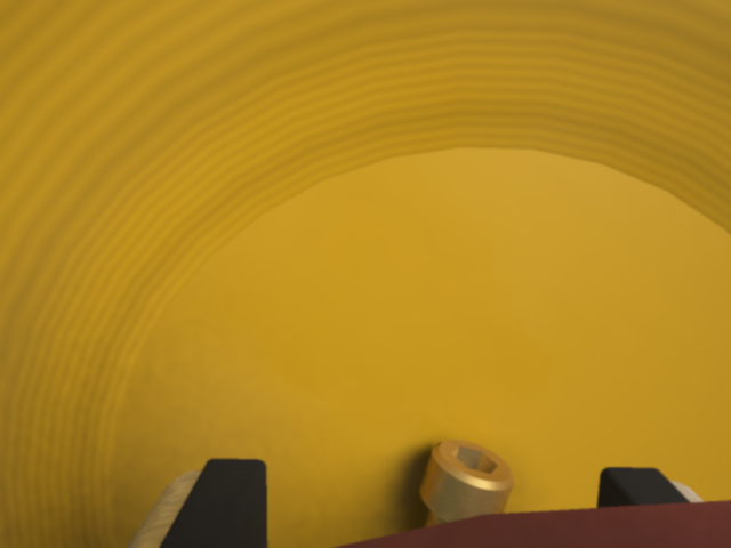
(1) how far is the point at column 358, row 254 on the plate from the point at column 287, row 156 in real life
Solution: 22 mm
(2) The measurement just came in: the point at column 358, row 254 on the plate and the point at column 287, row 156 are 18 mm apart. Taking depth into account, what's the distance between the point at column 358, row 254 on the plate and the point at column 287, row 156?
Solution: 18 mm
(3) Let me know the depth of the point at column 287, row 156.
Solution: 81 mm
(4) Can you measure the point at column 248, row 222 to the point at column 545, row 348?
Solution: 51 mm
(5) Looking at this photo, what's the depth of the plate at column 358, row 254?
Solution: 85 mm
